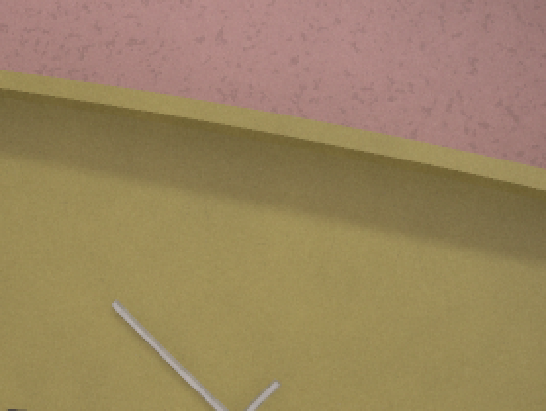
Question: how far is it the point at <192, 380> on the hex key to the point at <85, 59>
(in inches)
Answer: 5.5

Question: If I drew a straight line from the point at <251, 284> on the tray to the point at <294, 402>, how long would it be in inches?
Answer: 1.9

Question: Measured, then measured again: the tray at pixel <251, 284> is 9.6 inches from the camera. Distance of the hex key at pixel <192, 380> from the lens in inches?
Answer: 9.5

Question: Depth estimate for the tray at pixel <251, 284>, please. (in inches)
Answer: 9.6

